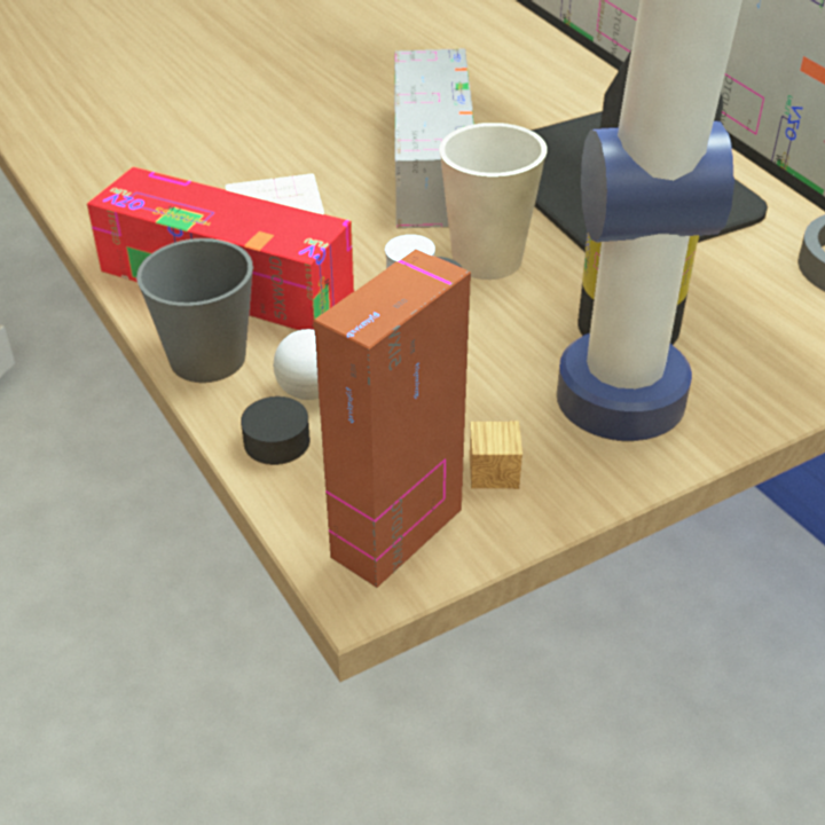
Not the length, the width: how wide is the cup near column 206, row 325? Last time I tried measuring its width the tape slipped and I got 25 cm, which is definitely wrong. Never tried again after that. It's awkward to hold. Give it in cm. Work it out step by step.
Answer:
Depth ~ 83.0 cm
Opposite edges: (148, 310), (249, 310)
Size in the image = 249 - 148 = 101 px
Focal length ~ 1170 px
Actual size = depth * size in the image / focal length = 83.0 * 101 / 1170 = 7.2 cm
